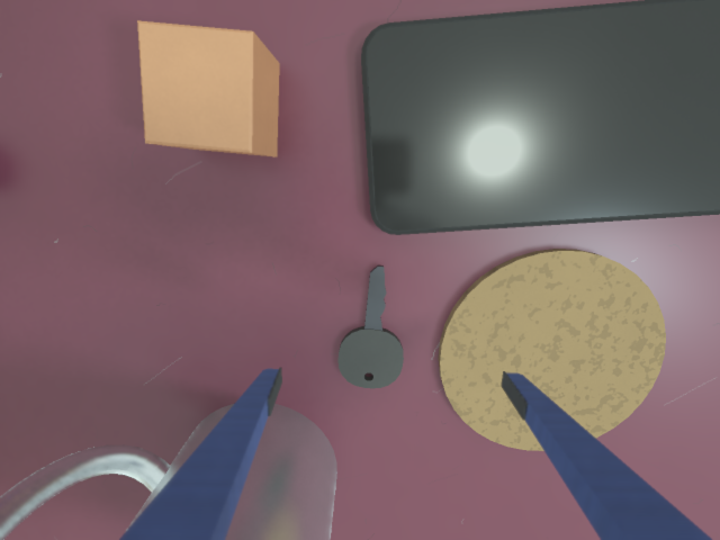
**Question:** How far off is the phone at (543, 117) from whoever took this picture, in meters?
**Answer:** 0.122 meters

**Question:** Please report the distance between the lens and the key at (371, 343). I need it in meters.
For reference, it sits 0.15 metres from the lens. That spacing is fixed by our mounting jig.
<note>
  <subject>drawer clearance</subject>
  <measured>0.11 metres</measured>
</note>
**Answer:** 0.15 meters

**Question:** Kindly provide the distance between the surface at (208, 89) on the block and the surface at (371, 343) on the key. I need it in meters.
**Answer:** 0.105 meters

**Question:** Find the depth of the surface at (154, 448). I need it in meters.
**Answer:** 0.17 meters

